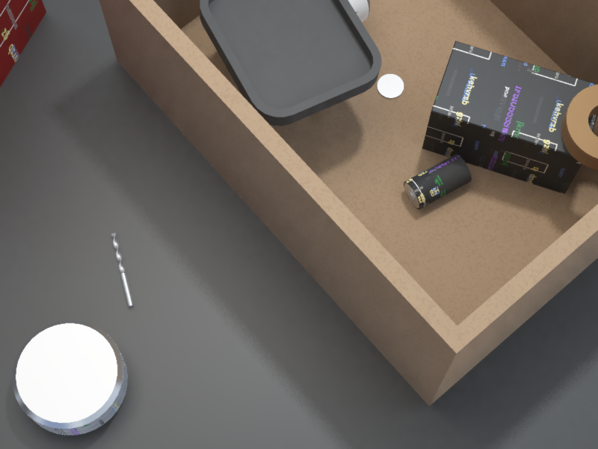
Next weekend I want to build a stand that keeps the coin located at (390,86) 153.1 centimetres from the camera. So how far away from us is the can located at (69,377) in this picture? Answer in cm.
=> 91.3 centimetres
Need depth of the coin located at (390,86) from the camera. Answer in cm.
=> 103.2 centimetres
